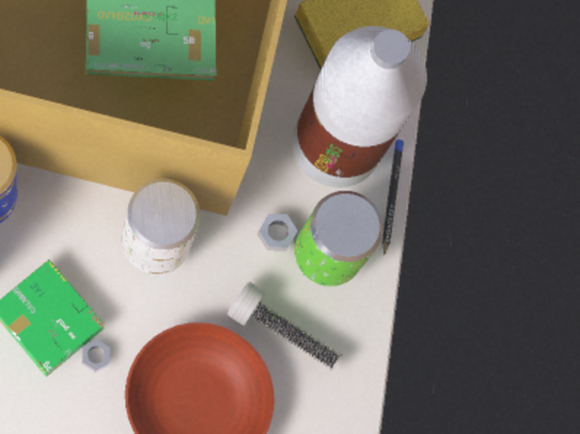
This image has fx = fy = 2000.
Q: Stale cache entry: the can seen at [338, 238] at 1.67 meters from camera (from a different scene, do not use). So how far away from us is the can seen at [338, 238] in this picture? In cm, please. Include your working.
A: Physical size ≈ 6.3 cm
Edges: (309, 219), (368, 258)
Apparent size = √((368 − 309)² + (258 − 219)²) = 71 px
Distance = focal length × physical size / apparent size = 2000 × 6.3 / 71 = 177.5 cm
